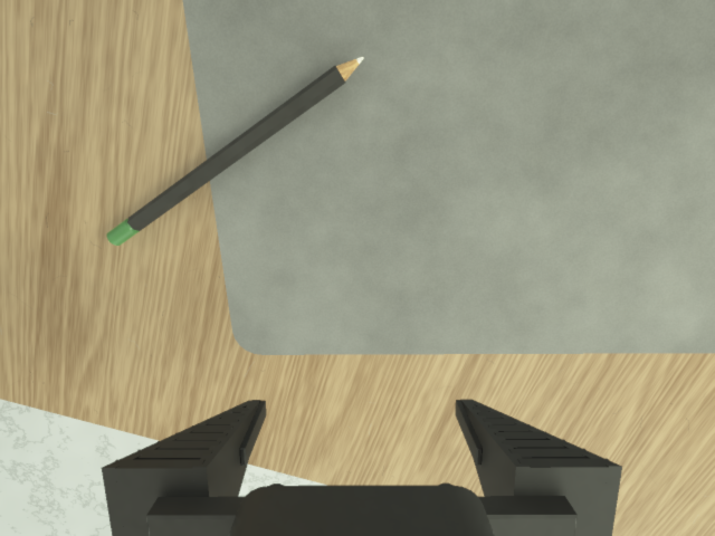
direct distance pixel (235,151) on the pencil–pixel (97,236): 85 mm
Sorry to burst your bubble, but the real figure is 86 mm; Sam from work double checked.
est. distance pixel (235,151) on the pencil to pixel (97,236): 86 mm
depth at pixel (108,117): 180 mm
